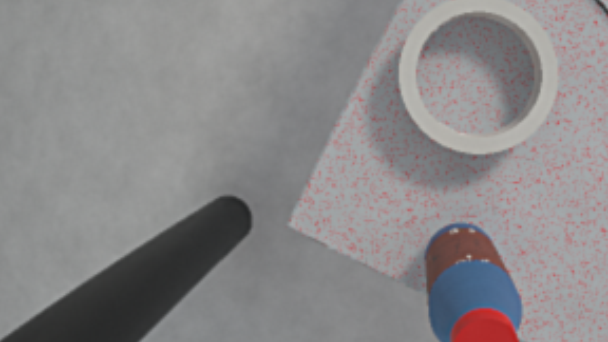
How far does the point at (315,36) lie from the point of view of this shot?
40.6 inches.
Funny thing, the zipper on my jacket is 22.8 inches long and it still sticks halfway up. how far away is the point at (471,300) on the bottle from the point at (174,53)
36.1 inches.
